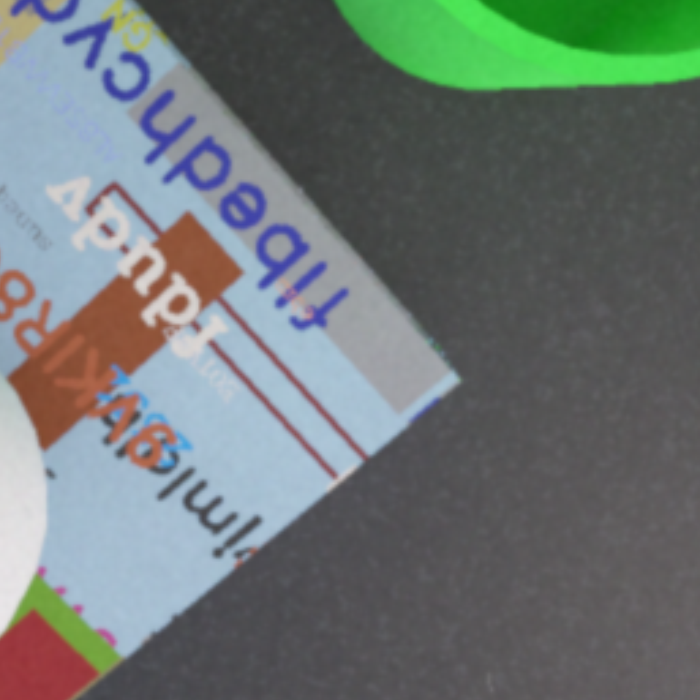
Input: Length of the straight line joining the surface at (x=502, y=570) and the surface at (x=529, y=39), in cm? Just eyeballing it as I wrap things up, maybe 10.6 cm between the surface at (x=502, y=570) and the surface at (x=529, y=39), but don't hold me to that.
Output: 15.5 cm
